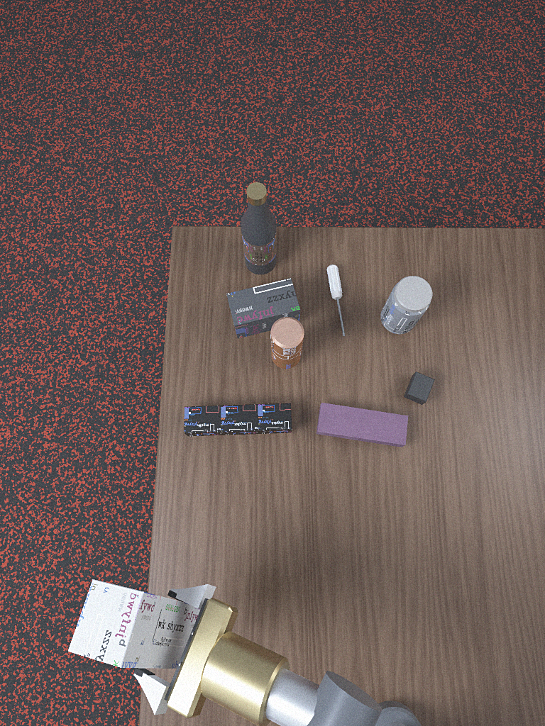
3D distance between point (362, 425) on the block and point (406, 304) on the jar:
21.5 centimeters.
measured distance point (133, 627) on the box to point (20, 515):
124 centimeters.
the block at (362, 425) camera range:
91.2 centimeters.
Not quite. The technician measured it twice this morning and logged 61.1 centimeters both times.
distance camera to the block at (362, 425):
61.1 centimeters.
